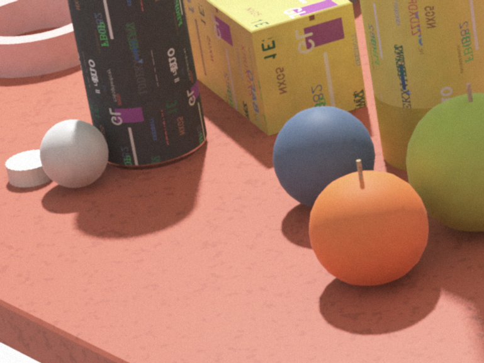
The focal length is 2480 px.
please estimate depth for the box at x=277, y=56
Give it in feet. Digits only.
4.8
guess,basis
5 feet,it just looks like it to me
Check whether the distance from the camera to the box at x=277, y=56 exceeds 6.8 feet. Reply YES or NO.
NO
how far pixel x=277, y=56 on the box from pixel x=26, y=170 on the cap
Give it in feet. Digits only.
0.5
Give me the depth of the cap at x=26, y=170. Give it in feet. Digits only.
4.8
